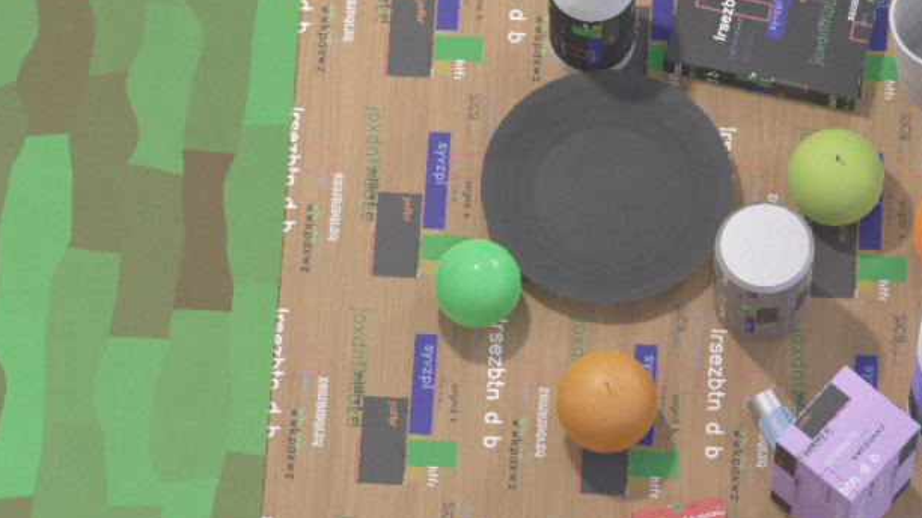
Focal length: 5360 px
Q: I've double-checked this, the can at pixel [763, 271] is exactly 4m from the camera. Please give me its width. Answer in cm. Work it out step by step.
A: Distance from the camera ≈ 400.0 cm, as given
Opposite edges: (714, 268), (811, 275)
Apparent size = √((811 − 714)² + (275 − 268)²) = 97 px
Real size = distance from the camera × apparent size / focal length = 400.0 × 97 / 5360 = 7.2 cm
